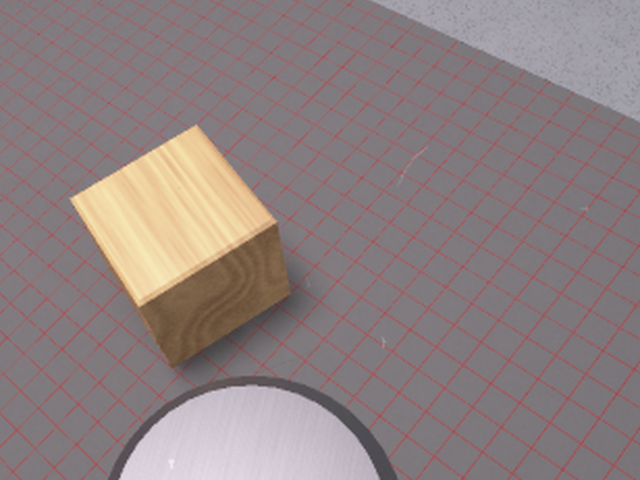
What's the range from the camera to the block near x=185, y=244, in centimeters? 28
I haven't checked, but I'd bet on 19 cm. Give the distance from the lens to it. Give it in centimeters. 28
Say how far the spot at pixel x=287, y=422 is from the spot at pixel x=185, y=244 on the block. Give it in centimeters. 12
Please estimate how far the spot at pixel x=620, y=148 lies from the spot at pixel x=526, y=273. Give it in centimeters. 7
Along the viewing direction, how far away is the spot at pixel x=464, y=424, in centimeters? 30
